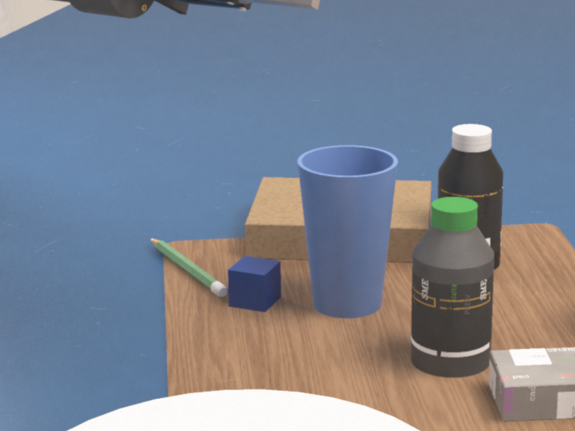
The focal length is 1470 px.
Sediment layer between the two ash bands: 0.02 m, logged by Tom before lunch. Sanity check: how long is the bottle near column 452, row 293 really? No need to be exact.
About 0.12 m.
